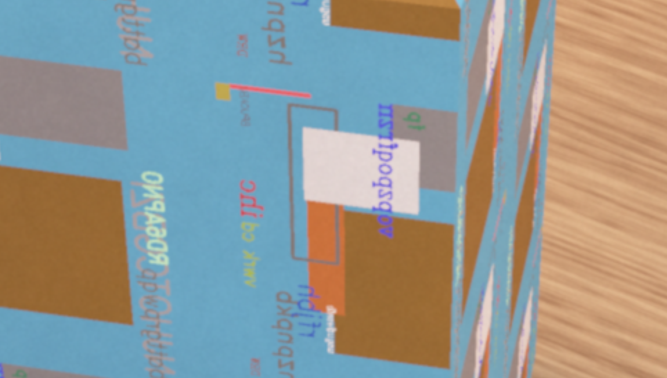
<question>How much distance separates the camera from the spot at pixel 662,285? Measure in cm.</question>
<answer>51.2 cm or so.</answer>
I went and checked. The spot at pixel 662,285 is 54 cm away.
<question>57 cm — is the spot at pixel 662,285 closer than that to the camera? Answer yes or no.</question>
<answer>yes</answer>
